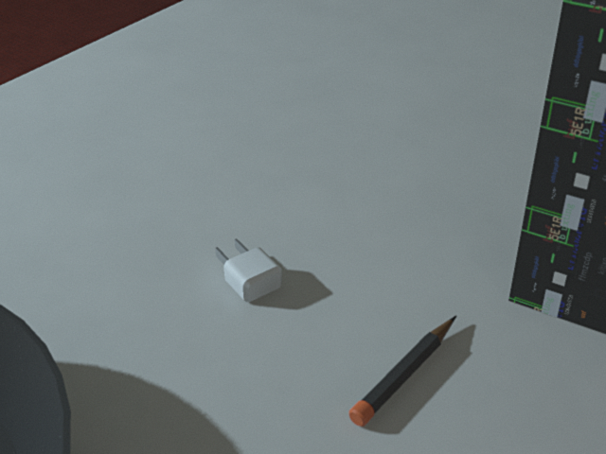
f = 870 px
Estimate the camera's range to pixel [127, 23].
About 2685 millimetres
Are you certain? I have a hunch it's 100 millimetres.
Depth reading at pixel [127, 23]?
About 2685 millimetres
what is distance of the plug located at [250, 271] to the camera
About 462 millimetres
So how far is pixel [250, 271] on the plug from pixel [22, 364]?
About 127 millimetres
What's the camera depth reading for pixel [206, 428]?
About 402 millimetres
